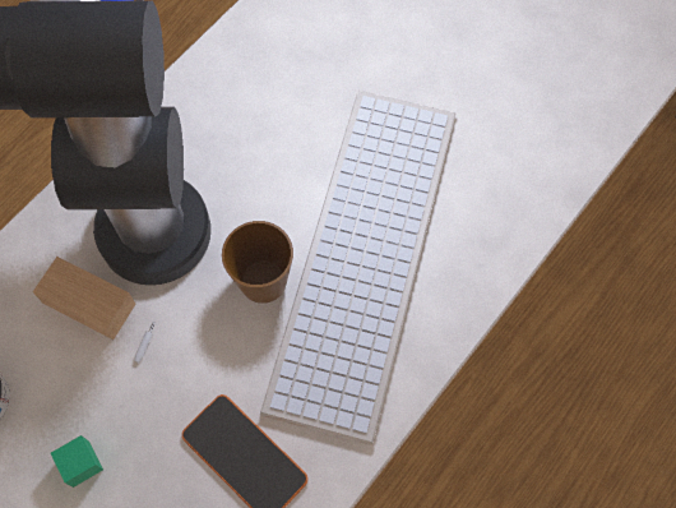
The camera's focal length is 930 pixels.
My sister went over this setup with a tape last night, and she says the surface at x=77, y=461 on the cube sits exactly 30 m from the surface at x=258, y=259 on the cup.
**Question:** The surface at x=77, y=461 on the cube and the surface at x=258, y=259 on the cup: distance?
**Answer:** Roughly 30.4 cm. The 30 m figure must have the wrong number or unit.

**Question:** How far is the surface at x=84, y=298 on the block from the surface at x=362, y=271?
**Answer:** about 32.1 cm

